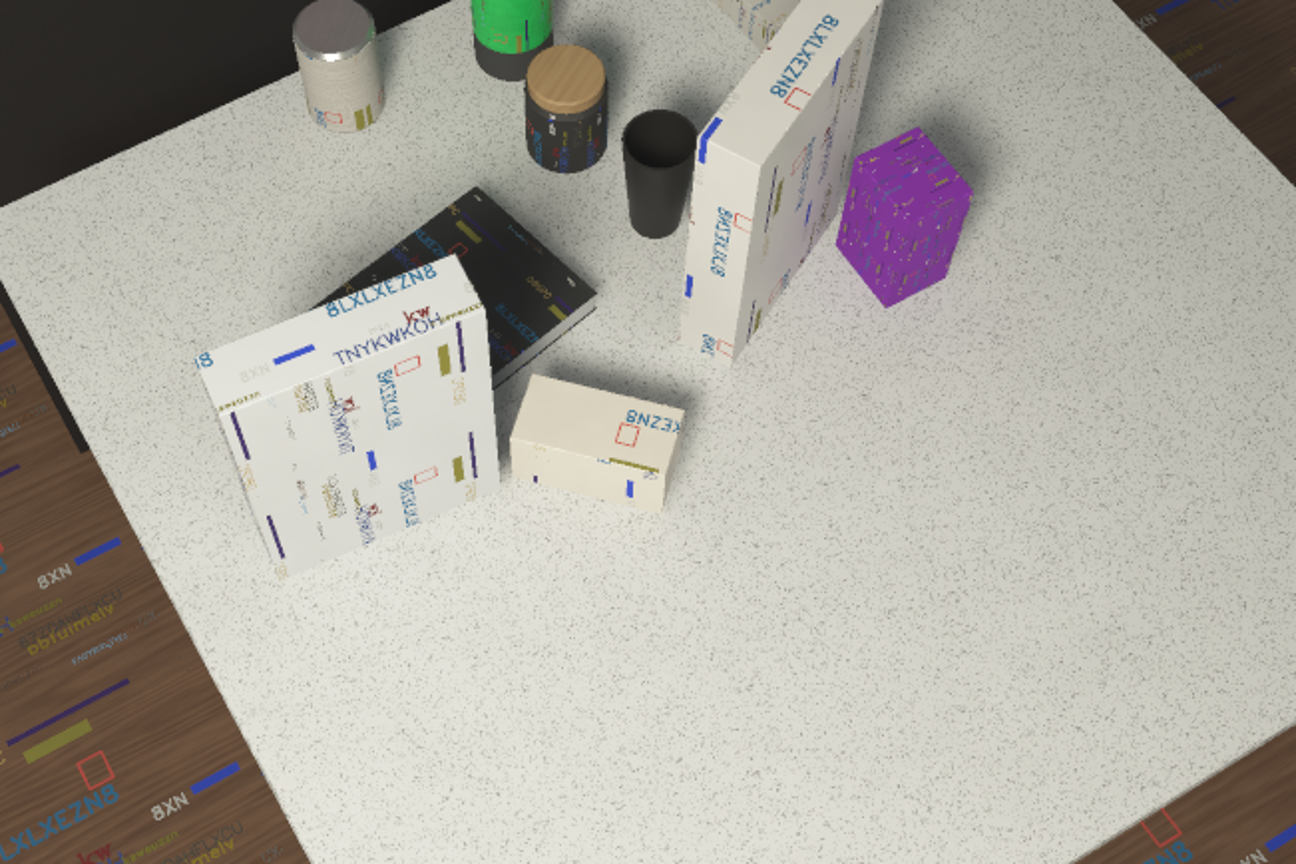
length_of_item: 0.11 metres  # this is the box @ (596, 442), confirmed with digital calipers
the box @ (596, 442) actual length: 0.11 metres
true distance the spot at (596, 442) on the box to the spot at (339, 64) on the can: 0.36 metres
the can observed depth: 1.29 metres
